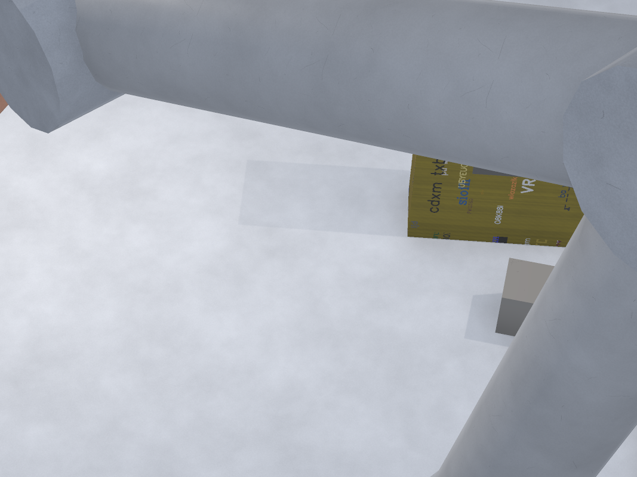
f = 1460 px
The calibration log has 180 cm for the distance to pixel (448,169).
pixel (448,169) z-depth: 180 cm.
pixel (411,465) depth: 165 cm.
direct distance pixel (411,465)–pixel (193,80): 68 cm.
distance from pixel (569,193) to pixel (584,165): 98 cm.
